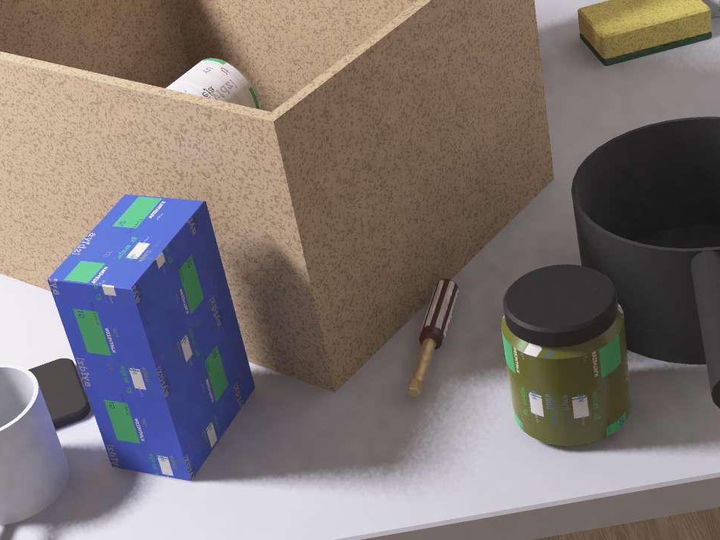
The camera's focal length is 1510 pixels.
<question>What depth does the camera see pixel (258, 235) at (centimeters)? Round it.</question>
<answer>101 cm</answer>
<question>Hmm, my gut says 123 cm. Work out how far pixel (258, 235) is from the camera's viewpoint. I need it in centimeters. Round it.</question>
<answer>101 cm</answer>
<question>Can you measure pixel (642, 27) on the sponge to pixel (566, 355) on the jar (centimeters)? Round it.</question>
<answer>54 cm</answer>
